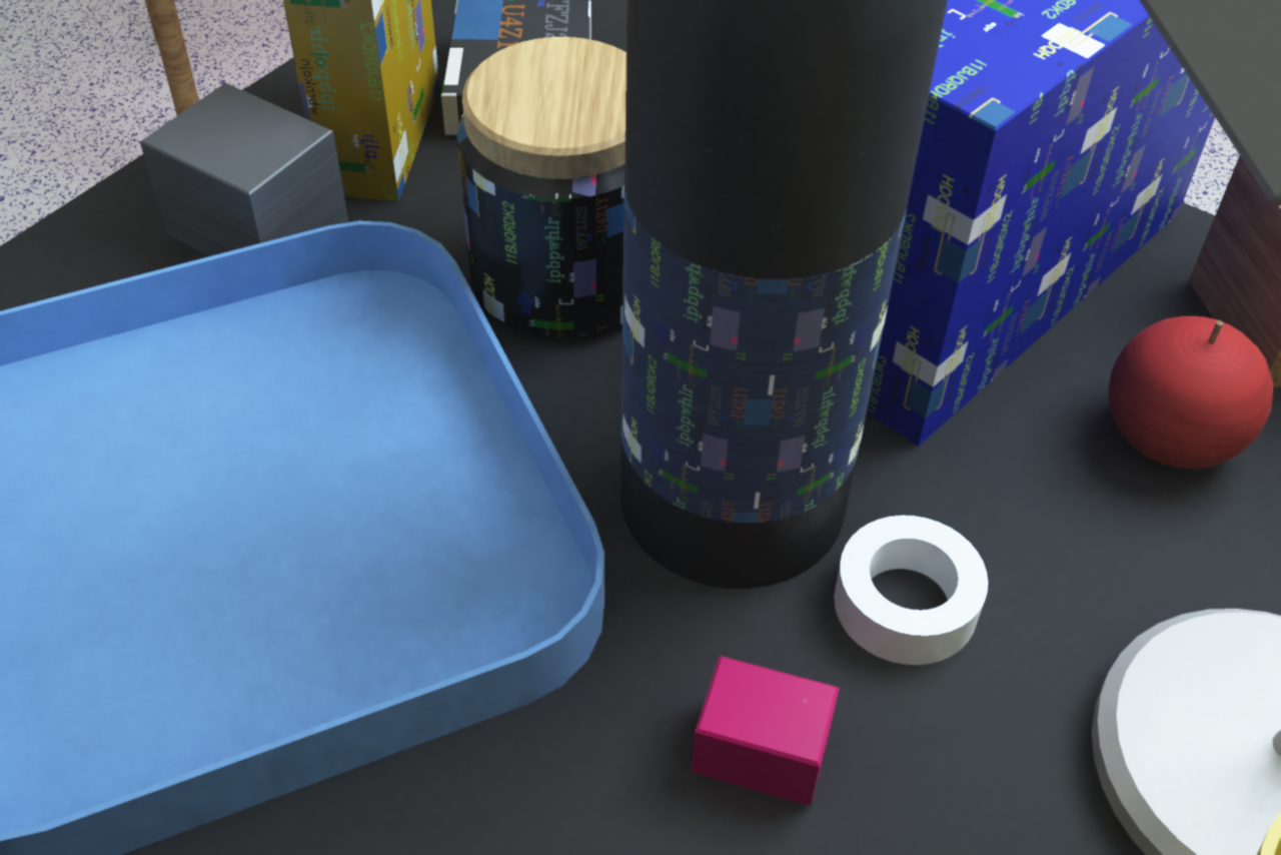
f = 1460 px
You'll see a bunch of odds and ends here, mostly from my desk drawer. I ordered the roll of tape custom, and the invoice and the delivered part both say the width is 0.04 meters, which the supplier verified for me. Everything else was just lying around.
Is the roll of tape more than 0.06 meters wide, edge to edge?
Nope.
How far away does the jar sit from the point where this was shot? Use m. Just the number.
0.44
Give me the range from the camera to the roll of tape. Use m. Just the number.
0.4
